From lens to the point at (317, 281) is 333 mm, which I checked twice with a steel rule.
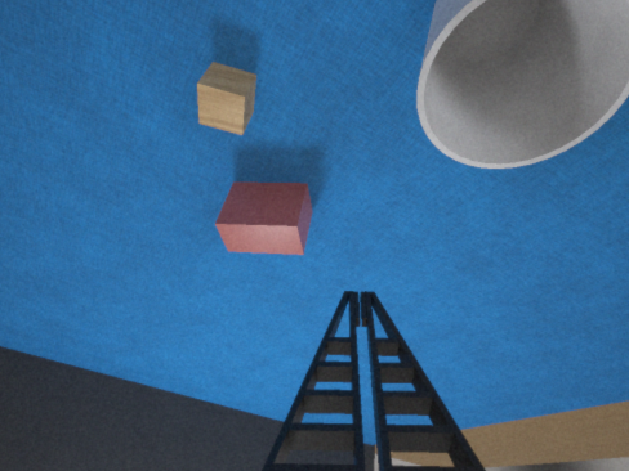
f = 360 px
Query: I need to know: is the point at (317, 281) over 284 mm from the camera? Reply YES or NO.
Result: YES
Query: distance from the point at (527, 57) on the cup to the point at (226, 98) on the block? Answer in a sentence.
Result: I get 136 mm.
